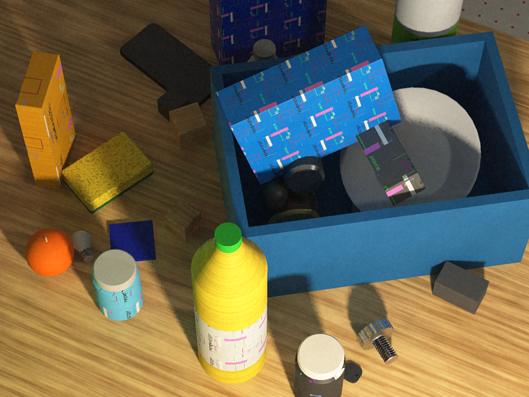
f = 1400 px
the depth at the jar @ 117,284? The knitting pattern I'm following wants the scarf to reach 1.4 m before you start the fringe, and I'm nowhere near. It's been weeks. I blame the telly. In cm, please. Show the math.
Physical size: about 5.8 cm
Edges: (94, 288), (140, 281)
Size in pixels = sqrt((140 - 94)^2 + (288 - 281)^2) = 47 px
Distance = focal length * physical size / size in pixels = 1400 * 5.8 / 47 = 172.8 cm
